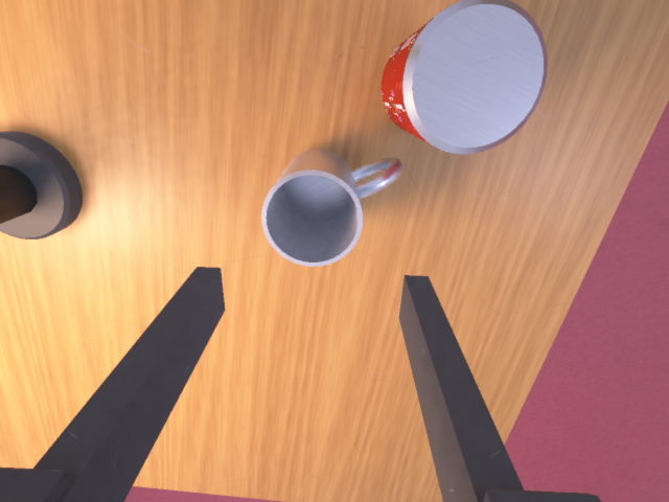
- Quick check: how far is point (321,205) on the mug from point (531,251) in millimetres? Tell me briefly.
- Around 202 millimetres, point to point.
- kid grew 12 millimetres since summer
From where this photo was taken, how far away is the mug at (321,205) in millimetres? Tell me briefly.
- Close to 320 millimetres.
